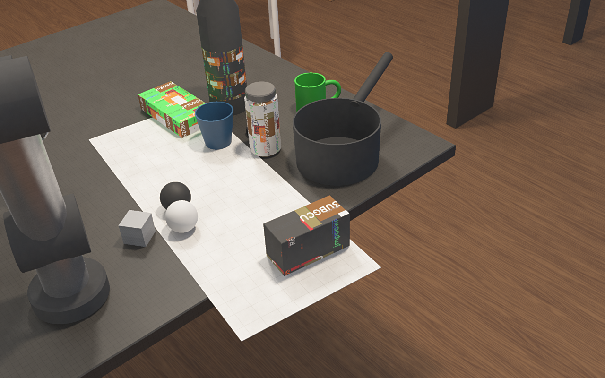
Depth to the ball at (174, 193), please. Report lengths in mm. Approx. 1189 mm
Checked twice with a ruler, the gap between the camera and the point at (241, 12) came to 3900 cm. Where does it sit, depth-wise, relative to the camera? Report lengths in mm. That 3900 cm doesn't fit this picture. I'd estimate 3860 mm.
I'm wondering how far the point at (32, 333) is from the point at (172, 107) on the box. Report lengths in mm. Approx. 605 mm
